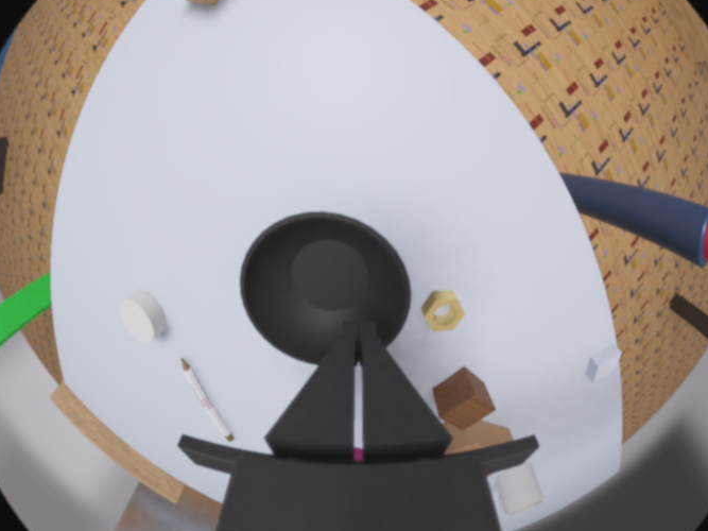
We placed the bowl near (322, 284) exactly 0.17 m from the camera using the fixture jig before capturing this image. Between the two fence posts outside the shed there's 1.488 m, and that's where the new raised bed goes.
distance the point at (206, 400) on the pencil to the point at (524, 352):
0.321 m
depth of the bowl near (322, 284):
0.17 m
